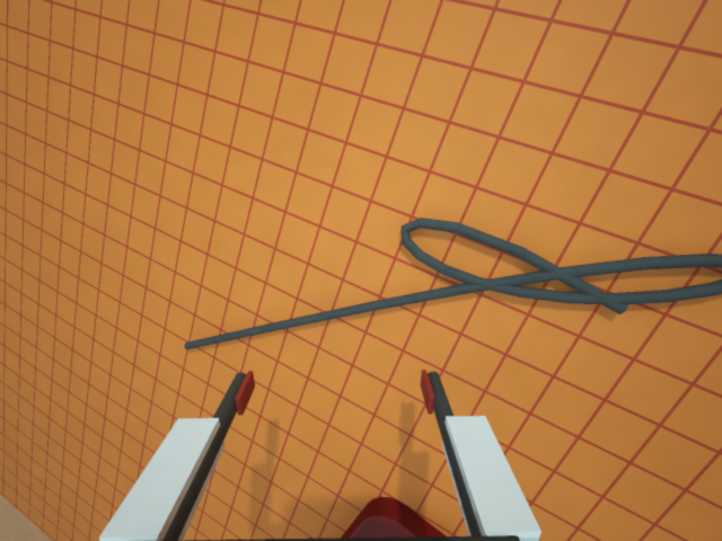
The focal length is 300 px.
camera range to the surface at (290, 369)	23.8cm.
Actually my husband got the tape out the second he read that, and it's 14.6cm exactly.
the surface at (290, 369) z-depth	14.6cm.
